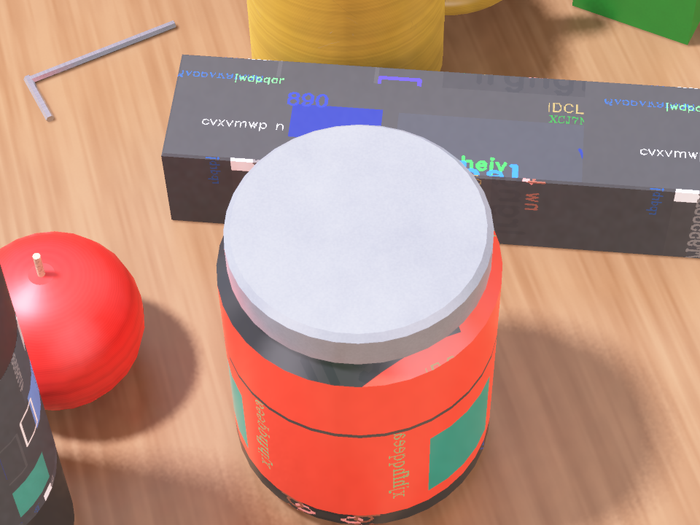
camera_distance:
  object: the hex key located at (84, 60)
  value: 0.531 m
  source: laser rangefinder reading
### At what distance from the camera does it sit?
0.531 m

